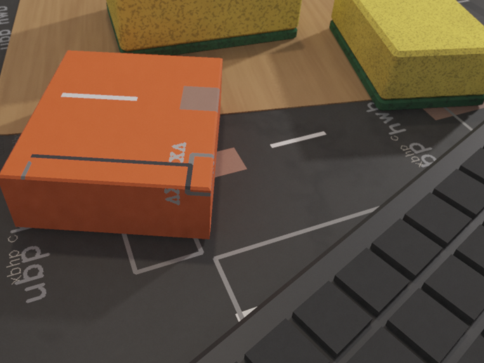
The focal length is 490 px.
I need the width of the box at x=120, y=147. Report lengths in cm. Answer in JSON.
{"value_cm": 7.2}
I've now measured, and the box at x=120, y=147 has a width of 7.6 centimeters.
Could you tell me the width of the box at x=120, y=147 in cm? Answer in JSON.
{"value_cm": 7.6}
